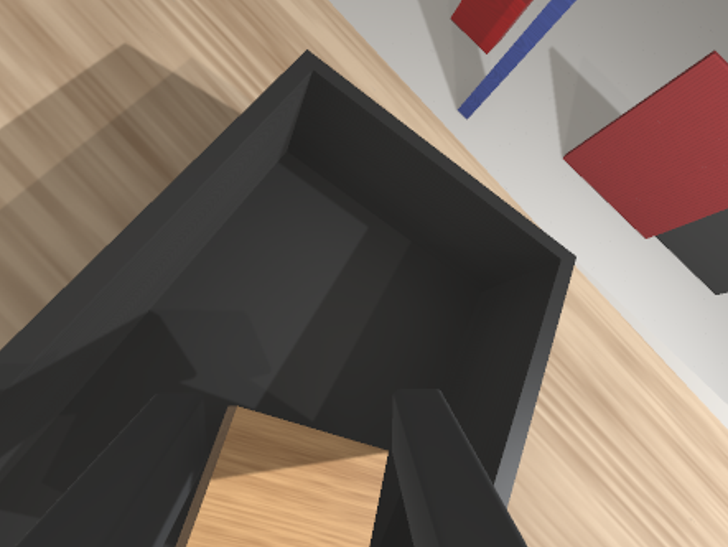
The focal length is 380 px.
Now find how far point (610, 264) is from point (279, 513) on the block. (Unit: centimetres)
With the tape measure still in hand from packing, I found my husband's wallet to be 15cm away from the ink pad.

about 174.7 cm

